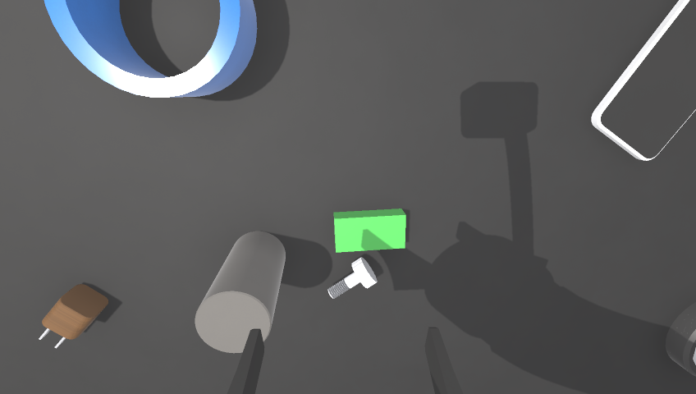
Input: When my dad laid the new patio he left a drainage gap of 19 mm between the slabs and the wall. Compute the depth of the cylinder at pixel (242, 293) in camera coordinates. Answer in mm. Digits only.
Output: 181
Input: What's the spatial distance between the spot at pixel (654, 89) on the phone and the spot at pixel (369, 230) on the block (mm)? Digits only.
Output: 239
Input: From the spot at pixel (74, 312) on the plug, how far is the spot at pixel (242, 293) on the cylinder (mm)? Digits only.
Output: 159
